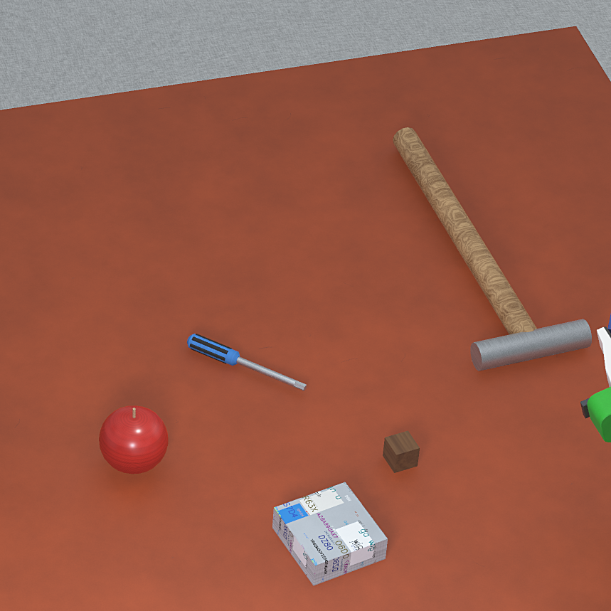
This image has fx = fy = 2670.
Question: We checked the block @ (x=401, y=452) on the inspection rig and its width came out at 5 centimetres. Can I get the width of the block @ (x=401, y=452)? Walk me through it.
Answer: True size ≈ 5.0 cm (as stated)
There's nothing to calculate: the width is 5.0 cm.
